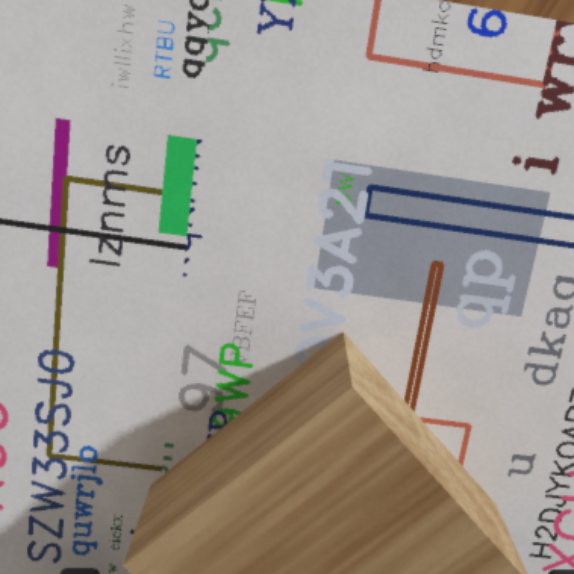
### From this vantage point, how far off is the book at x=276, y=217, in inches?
5.1 in

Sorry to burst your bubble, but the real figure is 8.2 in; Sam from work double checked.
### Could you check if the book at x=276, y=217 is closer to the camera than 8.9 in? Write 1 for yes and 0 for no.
1

